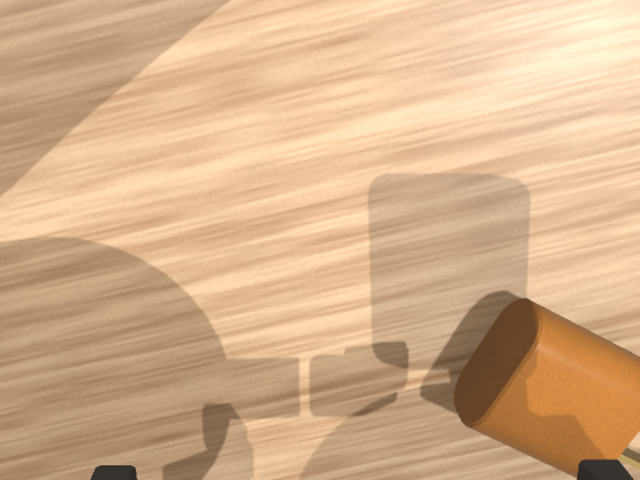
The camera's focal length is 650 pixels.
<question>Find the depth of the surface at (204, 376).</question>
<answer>6 inches from the camera.</answer>
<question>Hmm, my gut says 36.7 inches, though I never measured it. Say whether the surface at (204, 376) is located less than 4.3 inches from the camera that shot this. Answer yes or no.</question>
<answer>No</answer>
